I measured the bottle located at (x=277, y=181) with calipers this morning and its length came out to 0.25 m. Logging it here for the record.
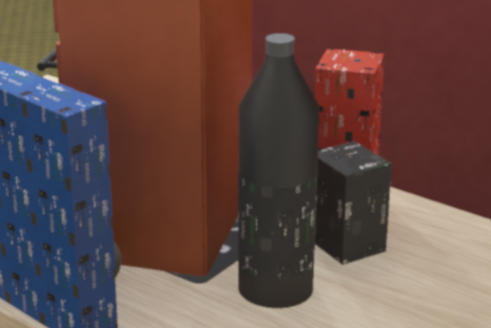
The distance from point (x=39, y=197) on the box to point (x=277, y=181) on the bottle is 0.2 m.
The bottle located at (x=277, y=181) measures 0.07 m across.
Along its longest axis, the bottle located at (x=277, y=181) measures 0.25 m.
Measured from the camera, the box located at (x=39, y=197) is 0.99 m away.
